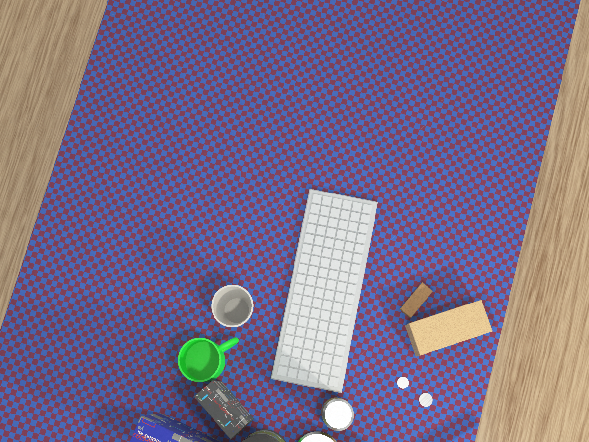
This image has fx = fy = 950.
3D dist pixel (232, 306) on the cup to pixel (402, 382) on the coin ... 0.34 m
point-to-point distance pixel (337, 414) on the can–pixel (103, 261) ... 0.53 m
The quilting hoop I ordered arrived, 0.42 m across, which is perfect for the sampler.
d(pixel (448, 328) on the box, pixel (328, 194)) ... 0.33 m
